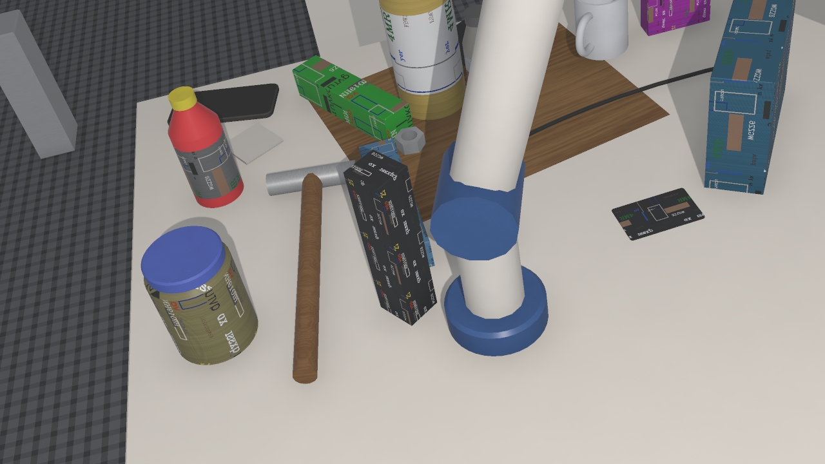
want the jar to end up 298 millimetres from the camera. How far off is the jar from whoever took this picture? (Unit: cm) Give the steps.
Physical size: about 14.5 cm
Edges: (168, 231), (232, 358)
Size in the image = sqrt((232 - 168)^2 + (358 - 231)^2) = 142 px
Focal length: about 970 px
Distance = focal length * physical size / size in the image = 970 * 14.5 / 142 = 99.0 cm
